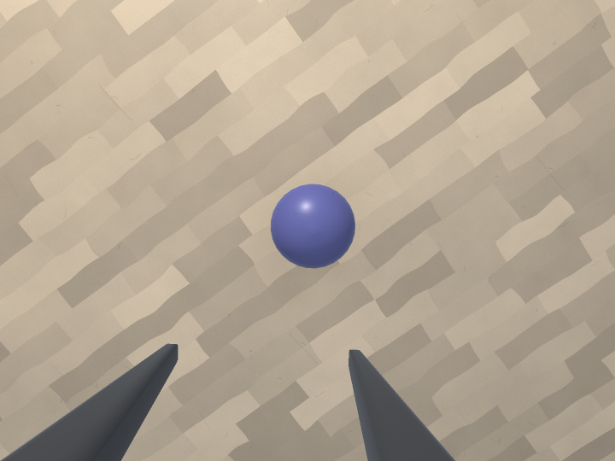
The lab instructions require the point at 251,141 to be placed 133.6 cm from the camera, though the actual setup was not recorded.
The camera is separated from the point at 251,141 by 23 cm.
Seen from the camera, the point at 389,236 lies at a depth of 23.8 cm.
